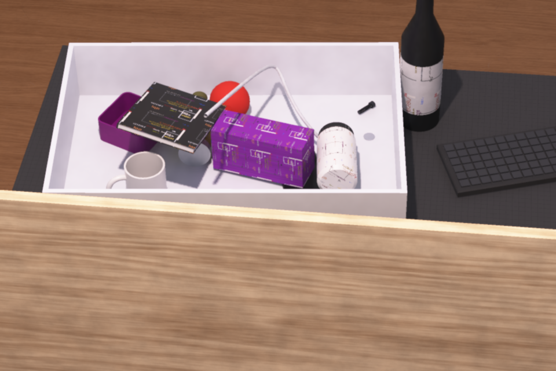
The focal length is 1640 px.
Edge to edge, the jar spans 7 centimetres.
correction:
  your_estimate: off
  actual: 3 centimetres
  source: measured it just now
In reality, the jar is 3 centimetres wide.
